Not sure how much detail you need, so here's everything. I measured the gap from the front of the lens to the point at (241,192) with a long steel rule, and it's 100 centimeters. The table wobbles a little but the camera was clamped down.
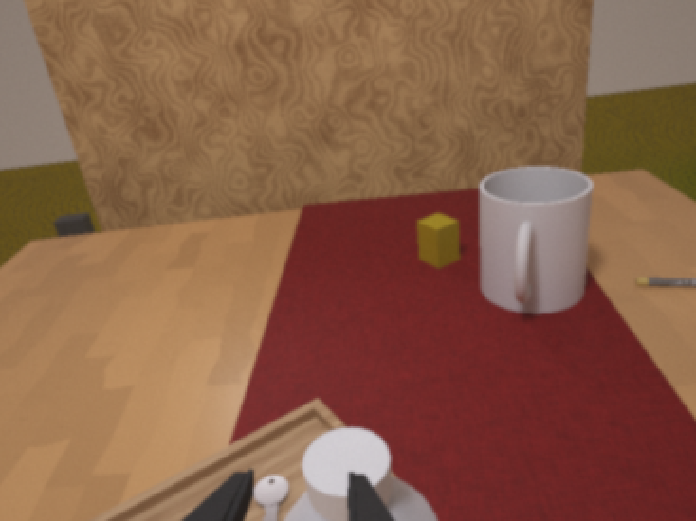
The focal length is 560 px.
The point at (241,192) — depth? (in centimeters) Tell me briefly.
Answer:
100 centimeters from the camera.
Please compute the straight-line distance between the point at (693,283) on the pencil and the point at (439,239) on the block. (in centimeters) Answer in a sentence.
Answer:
I get 22.4 centimeters.
